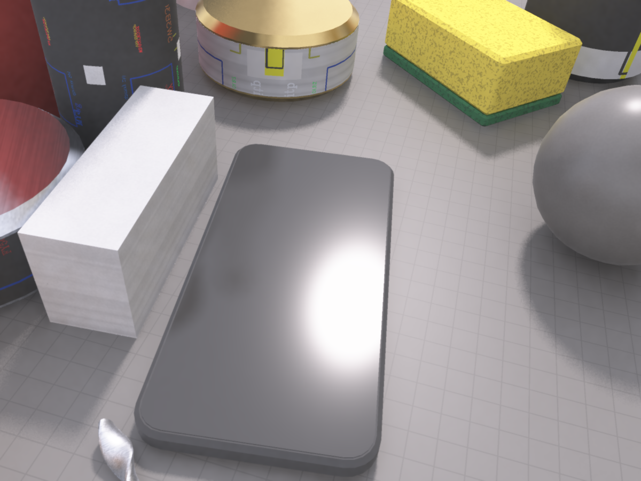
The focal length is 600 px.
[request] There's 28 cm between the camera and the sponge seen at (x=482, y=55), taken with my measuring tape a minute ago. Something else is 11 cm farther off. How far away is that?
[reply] Going by the figure you gave, it's 39 cm.
